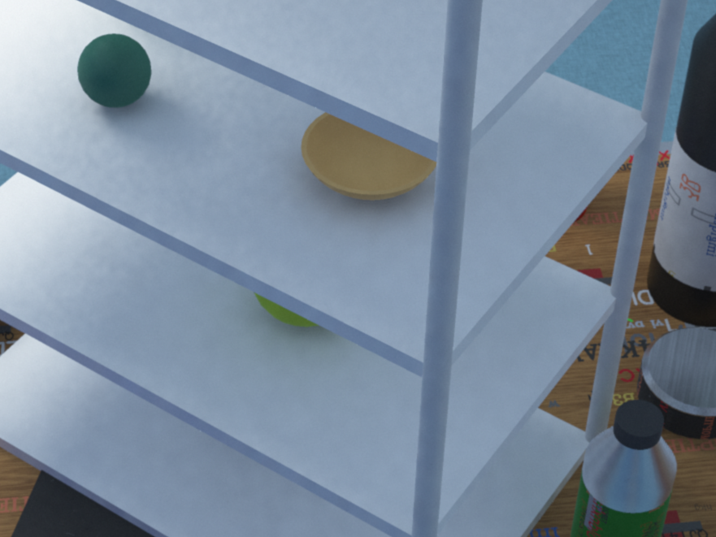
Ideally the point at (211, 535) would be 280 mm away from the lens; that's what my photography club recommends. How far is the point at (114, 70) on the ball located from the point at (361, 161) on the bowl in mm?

Approximately 152 mm.

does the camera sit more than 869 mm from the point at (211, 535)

Yes.

